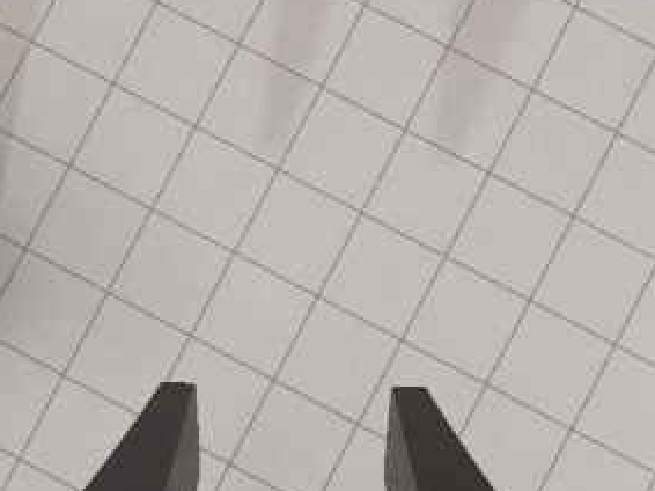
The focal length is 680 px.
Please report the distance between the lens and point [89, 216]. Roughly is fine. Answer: 14 cm.
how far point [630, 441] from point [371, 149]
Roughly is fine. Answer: About 8 cm.
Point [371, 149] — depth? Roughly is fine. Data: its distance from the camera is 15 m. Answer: That 15 m doesn't fit this picture. I'd estimate 15 cm.
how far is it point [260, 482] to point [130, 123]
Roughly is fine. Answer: Approximately 8 cm.
